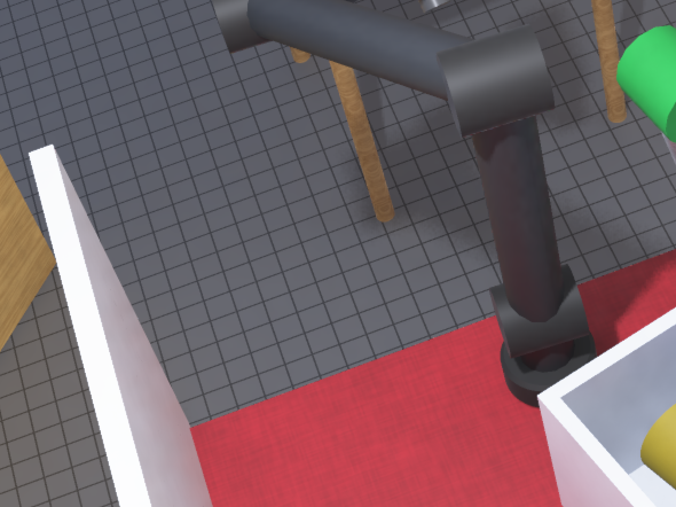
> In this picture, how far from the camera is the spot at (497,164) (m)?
1.47 m
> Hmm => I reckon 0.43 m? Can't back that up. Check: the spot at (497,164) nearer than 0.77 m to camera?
No
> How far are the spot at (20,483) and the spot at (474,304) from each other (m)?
0.68 m
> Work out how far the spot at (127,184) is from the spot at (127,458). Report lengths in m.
1.71 m
